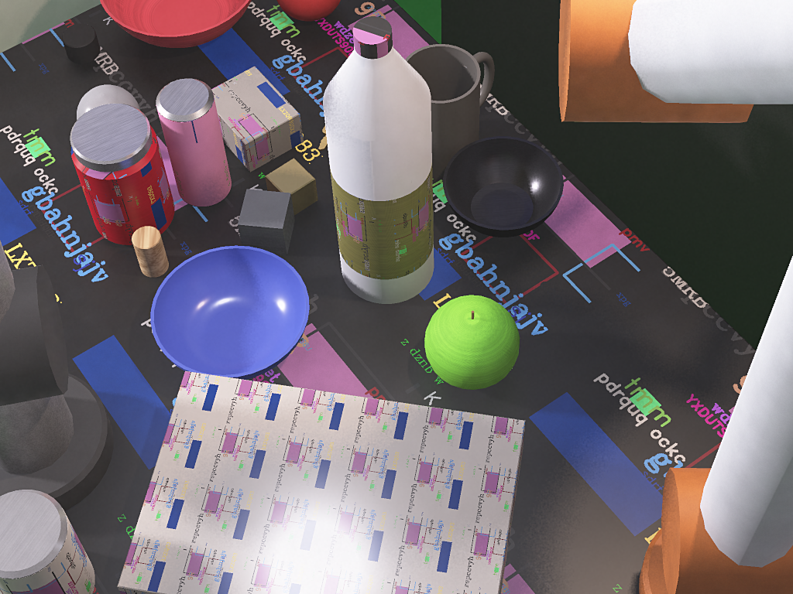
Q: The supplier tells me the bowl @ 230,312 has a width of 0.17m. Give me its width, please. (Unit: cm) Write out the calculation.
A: Physical size: about 17.0 cm (given)
There's nothing to calculate: the width is 17.0 cm.
